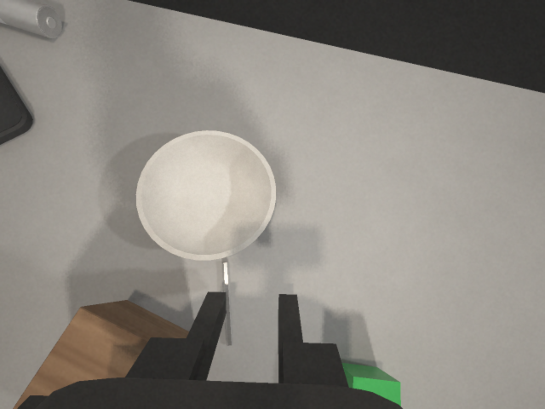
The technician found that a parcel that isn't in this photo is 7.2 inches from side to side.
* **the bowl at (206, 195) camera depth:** 6.8 inches
